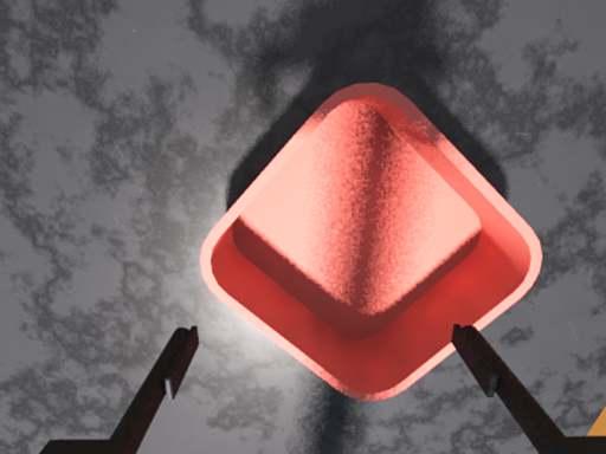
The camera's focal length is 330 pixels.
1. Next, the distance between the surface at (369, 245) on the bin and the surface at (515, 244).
11.5 centimetres
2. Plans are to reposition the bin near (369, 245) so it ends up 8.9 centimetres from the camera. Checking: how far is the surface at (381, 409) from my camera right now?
37.3 centimetres
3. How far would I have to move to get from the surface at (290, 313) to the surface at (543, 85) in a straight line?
28.6 centimetres
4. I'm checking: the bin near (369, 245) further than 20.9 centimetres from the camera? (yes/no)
yes
